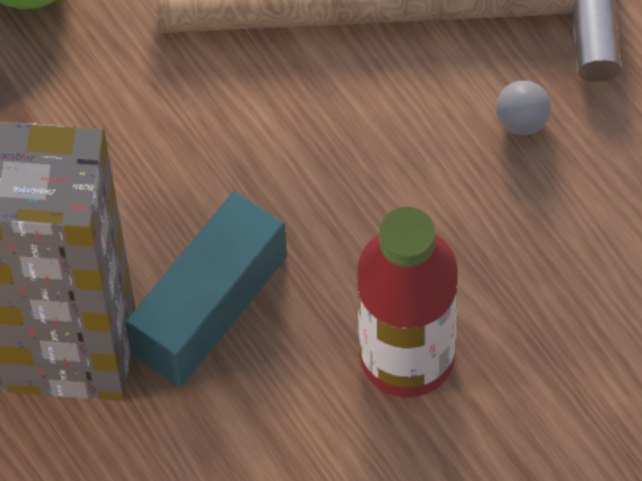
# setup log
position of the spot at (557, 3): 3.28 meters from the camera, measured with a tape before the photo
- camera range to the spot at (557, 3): 3.28 meters.
